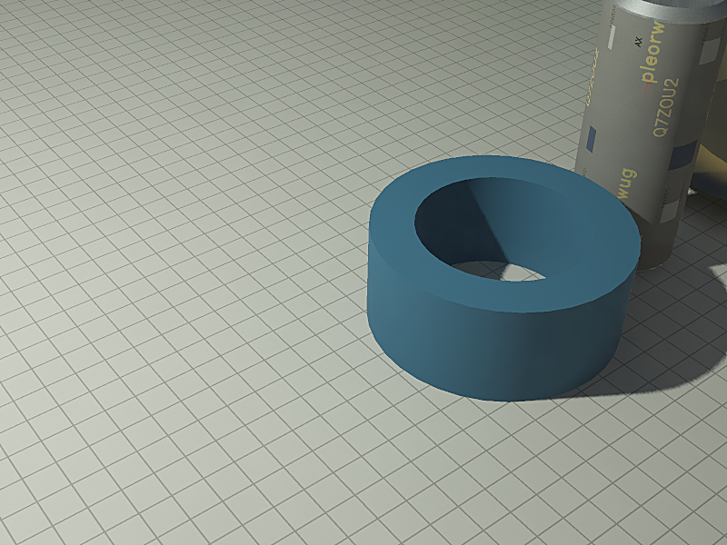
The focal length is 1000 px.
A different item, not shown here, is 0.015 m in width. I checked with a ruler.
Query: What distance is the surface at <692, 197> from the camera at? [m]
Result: 0.532 m
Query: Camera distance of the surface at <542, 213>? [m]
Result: 0.458 m
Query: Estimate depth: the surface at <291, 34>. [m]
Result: 0.681 m
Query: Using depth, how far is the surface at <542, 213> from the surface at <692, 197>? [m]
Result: 0.12 m
